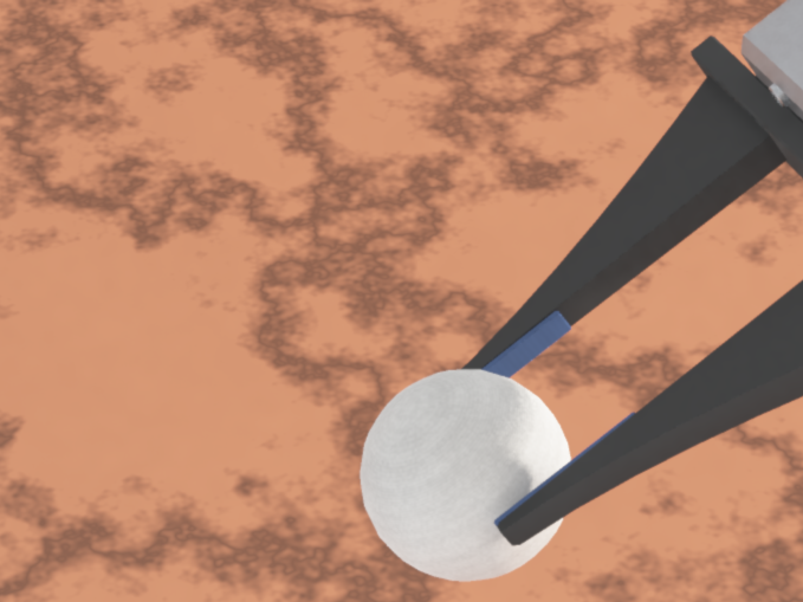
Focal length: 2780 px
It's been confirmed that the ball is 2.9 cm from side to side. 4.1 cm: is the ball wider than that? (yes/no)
No.
